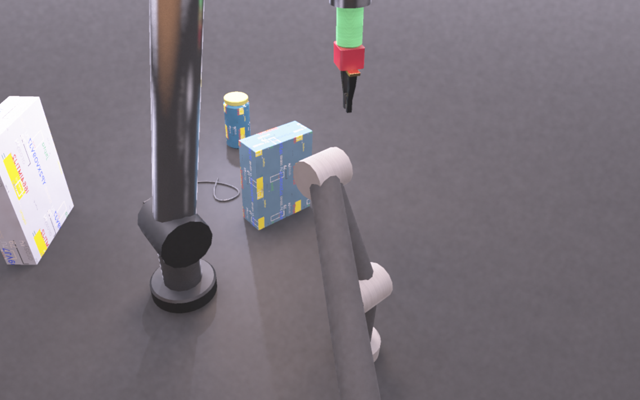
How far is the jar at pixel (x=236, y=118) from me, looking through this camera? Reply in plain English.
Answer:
The z-distance from the camera to the jar at pixel (x=236, y=118) is 135.3 centimeters.
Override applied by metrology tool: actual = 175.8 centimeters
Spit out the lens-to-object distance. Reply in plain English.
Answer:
Measured from the camera, the jar at pixel (x=236, y=118) is 175.8 centimeters away.
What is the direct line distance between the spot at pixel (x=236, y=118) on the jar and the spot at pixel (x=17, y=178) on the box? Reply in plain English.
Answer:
The Euclidean distance from the spot at pixel (x=236, y=118) on the jar to the spot at pixel (x=17, y=178) on the box measures 76 centimeters.
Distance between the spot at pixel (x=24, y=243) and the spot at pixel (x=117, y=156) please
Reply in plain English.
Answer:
The Euclidean distance from the spot at pixel (x=24, y=243) to the spot at pixel (x=117, y=156) measures 57.9 centimeters.
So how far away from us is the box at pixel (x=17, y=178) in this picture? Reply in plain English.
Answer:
The z-distance from the camera to the box at pixel (x=17, y=178) is 119.7 centimeters.
